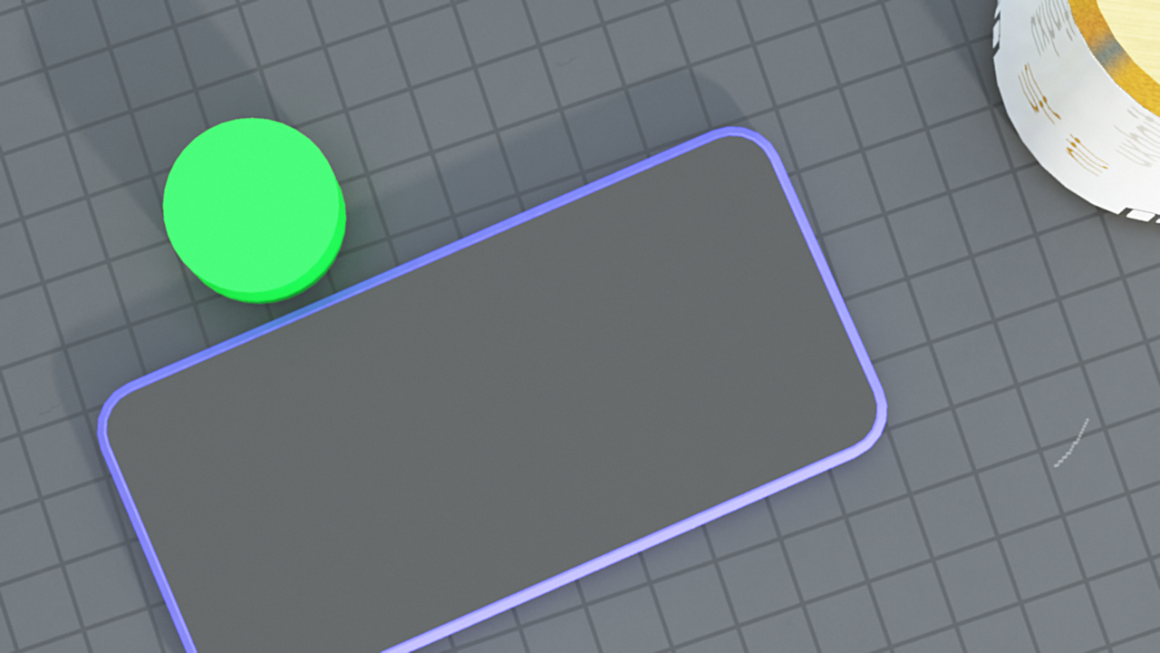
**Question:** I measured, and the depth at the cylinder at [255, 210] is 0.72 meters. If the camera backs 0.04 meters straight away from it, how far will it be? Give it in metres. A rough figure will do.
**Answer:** 0.76 meters.

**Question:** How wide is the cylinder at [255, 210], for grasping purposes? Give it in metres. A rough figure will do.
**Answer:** About 0.04 meters.

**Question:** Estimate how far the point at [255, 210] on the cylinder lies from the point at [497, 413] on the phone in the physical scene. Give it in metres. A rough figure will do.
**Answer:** About 0.06 meters.

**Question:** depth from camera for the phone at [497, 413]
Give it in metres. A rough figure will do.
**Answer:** About 0.73 meters.

